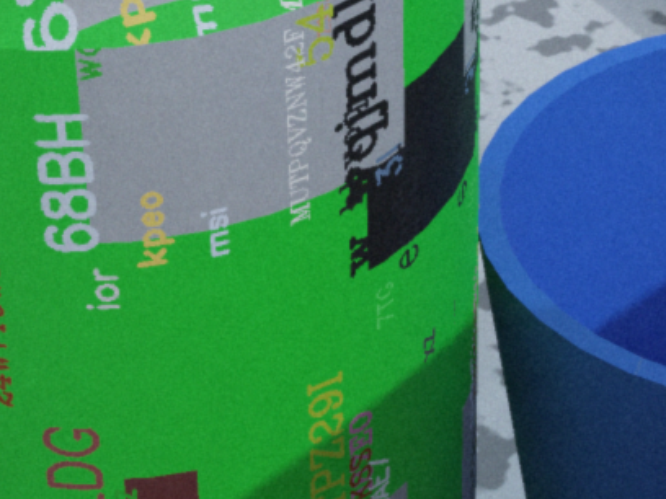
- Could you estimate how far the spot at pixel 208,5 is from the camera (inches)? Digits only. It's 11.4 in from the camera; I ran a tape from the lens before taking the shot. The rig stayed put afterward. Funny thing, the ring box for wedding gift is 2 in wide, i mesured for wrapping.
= 11.4
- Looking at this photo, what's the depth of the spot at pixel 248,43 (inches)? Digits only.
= 11.5
